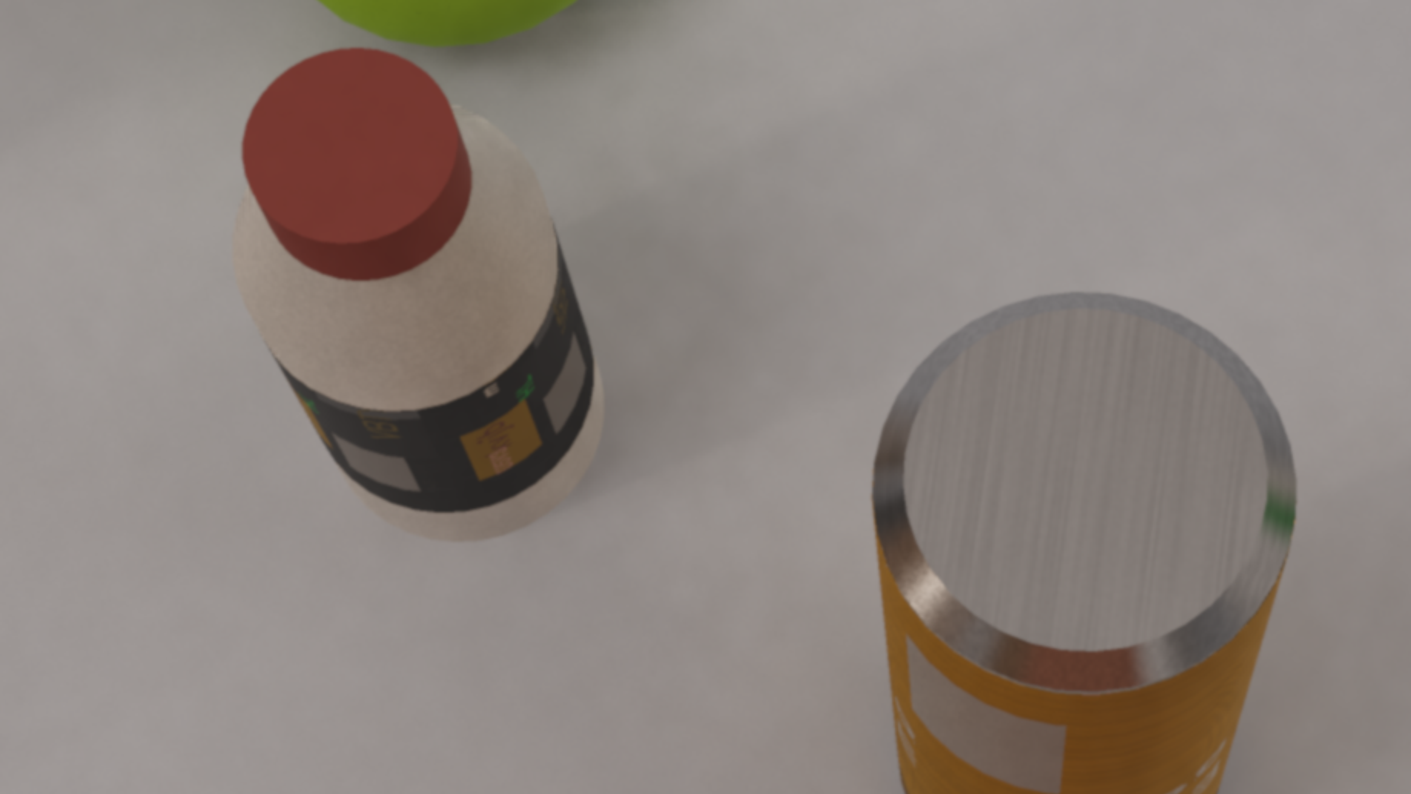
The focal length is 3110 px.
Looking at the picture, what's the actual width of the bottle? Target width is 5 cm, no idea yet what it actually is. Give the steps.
Depth ≈ 46.0 cm
Edges: (280, 366), (550, 218)
Span in pixels = √((550 − 280)² + (366 − 218)²) = 308 px
Actual span = depth × span in pixels ÷ focal length = 46.0 × 308 ÷ 3110 = 4.6 cm
